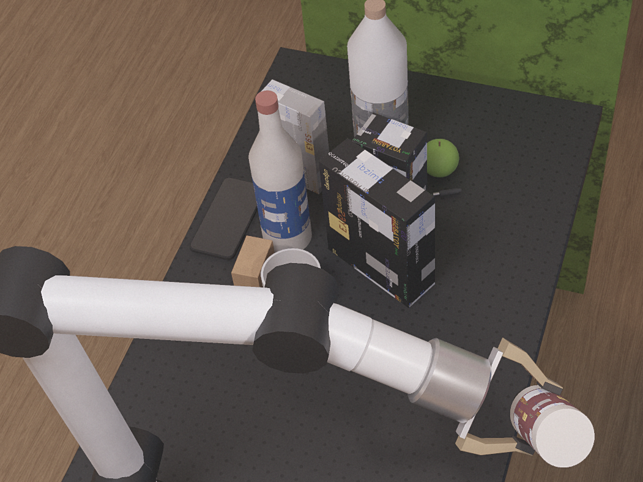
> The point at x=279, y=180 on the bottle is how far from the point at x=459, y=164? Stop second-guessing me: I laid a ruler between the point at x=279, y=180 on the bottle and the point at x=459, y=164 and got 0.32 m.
0.32 m
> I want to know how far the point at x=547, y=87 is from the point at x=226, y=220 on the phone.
0.6 m
